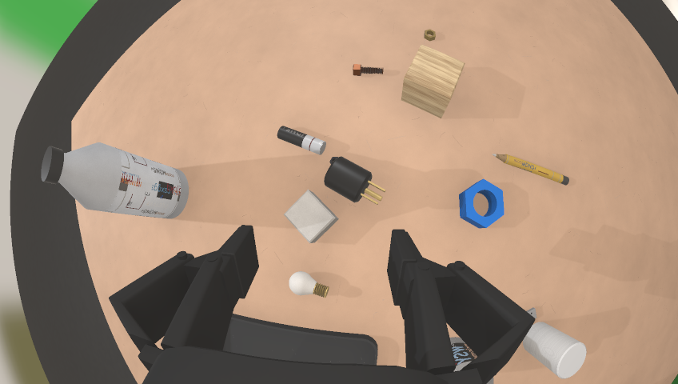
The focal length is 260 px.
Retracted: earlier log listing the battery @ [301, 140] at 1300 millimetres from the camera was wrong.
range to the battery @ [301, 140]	253 millimetres.
